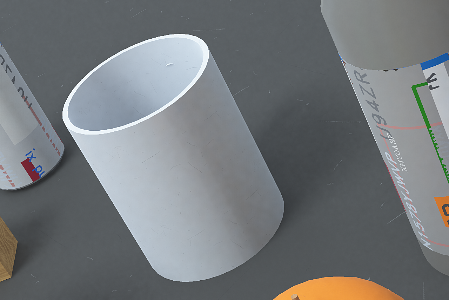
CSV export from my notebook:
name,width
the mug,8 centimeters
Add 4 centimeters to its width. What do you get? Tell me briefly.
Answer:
It works out to 12 centimeters.
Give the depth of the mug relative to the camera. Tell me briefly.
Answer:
Depth: 54 centimeters.
